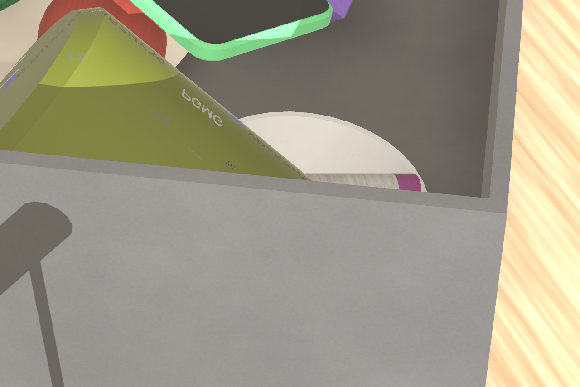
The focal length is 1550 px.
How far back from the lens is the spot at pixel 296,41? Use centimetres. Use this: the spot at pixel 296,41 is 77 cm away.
77
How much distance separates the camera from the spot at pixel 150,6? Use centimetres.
62.4
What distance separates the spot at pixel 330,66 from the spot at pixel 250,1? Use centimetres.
12.4
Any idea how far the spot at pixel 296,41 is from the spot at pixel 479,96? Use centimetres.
9.7
